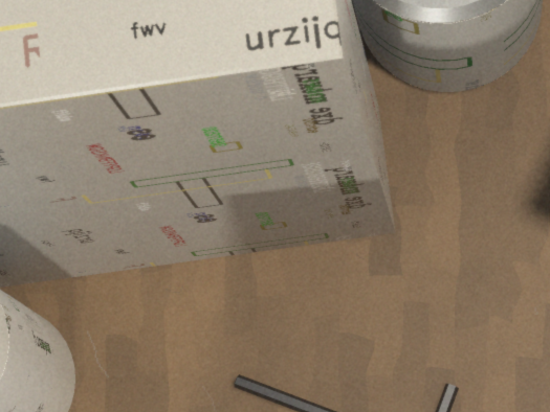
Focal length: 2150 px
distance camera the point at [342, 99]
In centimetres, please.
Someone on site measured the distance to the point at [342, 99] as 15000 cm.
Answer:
I think there's been a mix-up: it looks like 63 cm, not 15000 cm.
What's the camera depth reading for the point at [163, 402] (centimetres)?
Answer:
84 cm
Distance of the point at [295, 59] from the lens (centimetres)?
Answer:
58 cm
